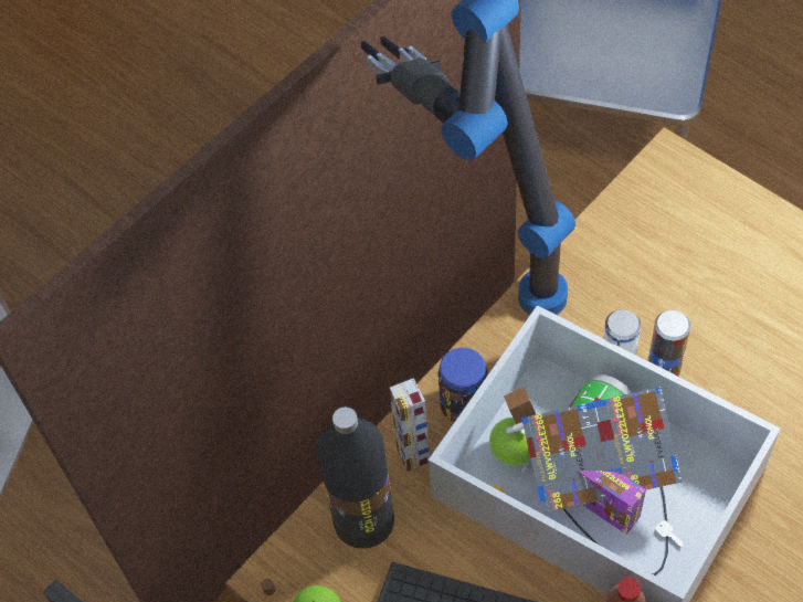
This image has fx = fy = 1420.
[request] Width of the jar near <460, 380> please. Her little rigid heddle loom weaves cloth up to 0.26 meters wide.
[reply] 0.06 meters
